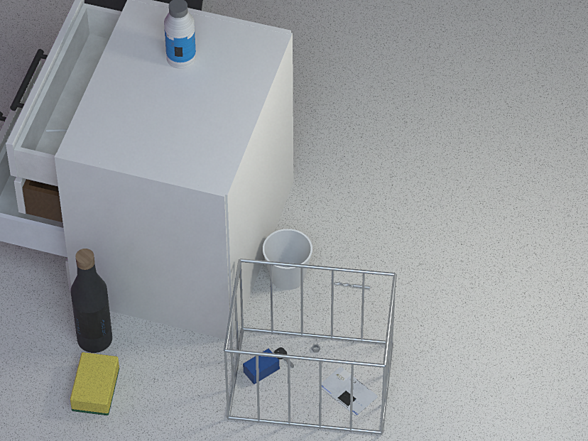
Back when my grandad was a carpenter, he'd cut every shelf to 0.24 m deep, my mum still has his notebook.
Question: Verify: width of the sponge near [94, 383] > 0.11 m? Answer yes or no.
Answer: No

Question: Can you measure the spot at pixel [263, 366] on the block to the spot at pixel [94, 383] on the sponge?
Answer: The distance is about 0.28 m.

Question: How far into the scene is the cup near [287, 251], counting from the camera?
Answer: It's roughly 4.13 m from the lens.

